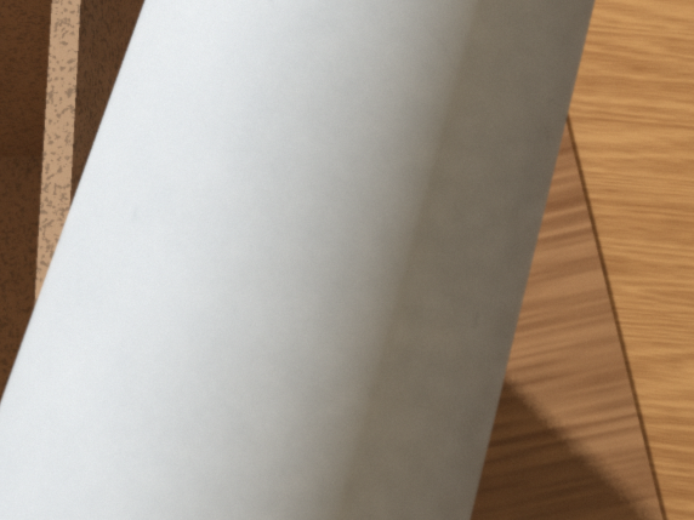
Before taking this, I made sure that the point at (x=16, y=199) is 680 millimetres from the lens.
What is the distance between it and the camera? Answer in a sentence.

That's 680 millimetres.

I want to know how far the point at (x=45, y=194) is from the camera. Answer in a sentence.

The depth is 443 millimetres.

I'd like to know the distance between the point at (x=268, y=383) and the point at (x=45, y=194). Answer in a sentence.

It comes to 245 millimetres.

